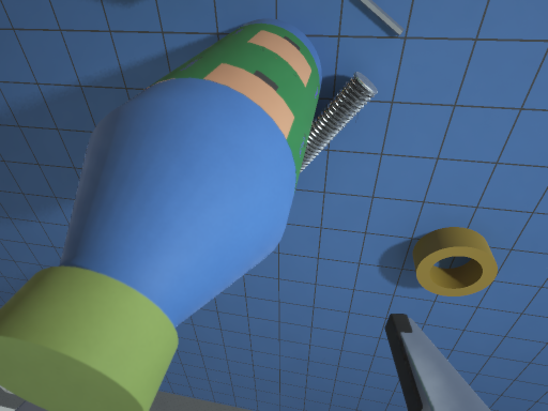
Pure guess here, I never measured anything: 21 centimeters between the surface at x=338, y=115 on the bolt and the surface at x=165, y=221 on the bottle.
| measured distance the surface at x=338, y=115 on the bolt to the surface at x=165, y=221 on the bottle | 13 centimeters |
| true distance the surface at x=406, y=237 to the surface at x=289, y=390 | 28 centimeters |
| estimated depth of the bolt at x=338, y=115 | 17 centimeters |
